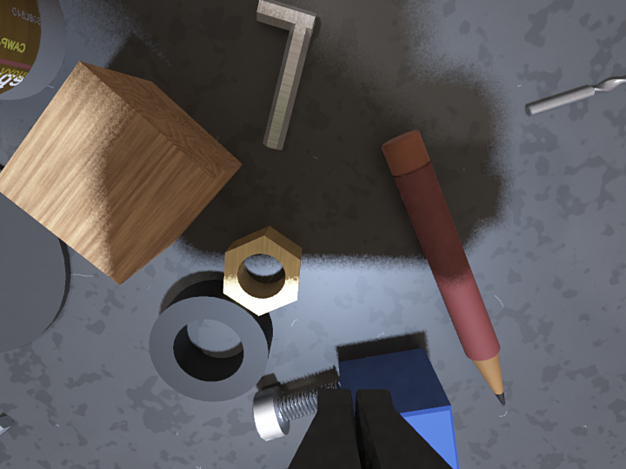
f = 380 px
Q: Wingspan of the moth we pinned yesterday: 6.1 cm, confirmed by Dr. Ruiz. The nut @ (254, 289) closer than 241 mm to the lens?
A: yes
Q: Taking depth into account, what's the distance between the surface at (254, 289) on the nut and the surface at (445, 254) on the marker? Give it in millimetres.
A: 85
